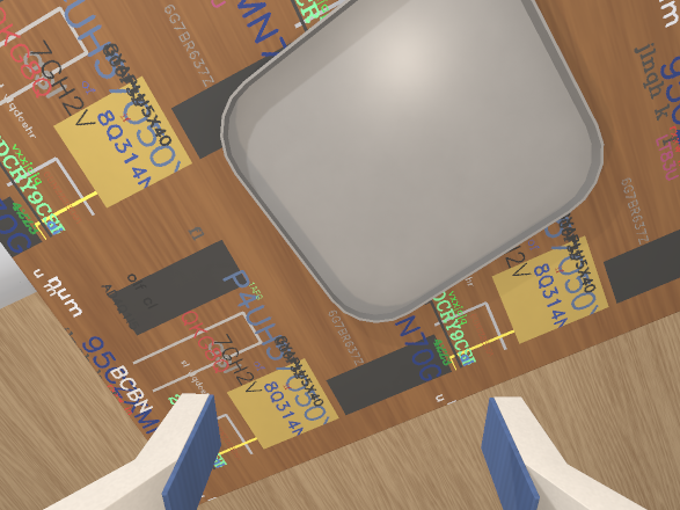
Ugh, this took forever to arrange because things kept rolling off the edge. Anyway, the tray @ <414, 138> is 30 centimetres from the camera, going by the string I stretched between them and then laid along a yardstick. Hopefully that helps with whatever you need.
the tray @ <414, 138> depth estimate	30 centimetres
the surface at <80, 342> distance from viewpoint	35.8 centimetres
